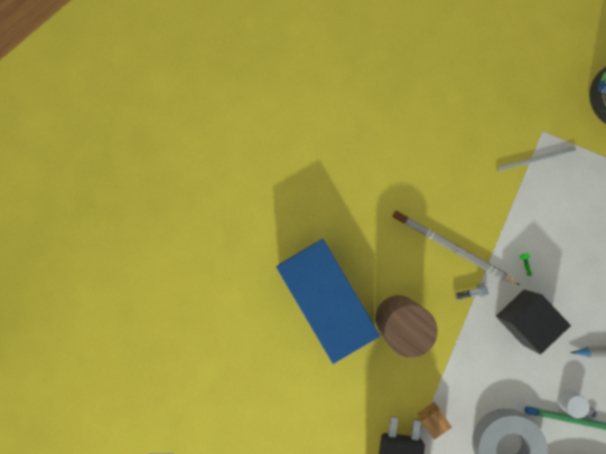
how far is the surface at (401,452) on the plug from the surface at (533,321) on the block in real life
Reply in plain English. 17.1 cm or so.
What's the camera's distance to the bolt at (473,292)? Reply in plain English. Estimated at 45.2 cm.
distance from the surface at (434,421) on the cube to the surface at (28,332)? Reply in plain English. It's about 39.7 cm.
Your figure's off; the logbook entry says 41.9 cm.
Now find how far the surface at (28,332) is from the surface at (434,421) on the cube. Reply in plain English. It comes to 41.9 cm.
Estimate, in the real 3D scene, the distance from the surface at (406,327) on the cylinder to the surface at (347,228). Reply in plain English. It comes to 11.9 cm.
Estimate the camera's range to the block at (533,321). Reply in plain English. 44.6 cm.
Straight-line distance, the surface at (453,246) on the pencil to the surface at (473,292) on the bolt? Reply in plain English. 5 cm
